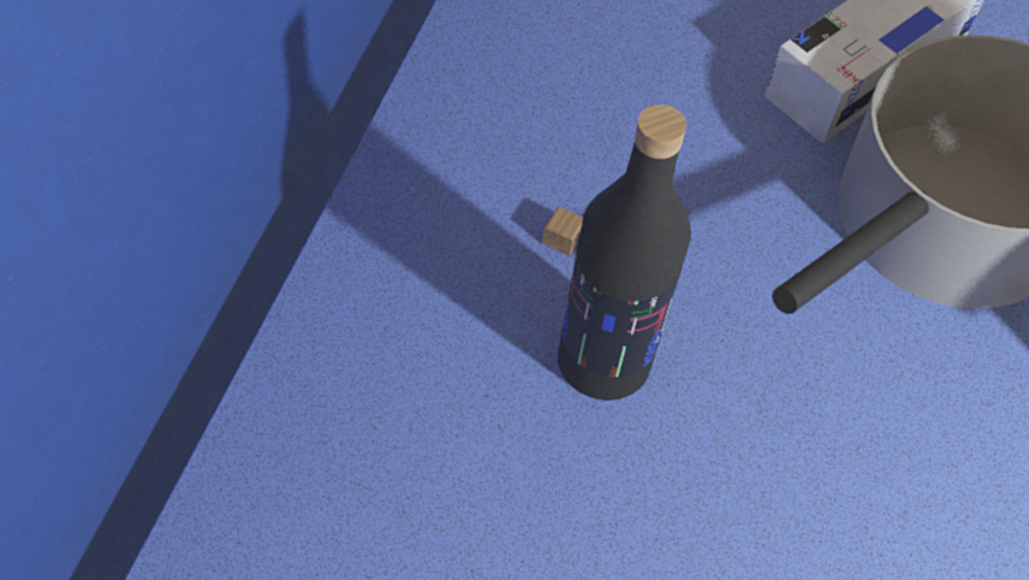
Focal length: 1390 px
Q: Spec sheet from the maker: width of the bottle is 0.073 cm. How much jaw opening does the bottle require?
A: Roughly 0.073 m. The 0.073 cm figure must have the wrong number or unit.
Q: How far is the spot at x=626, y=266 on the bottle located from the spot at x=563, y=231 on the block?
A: 0.218 m
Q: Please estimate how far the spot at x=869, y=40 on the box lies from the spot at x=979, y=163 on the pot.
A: 0.146 m
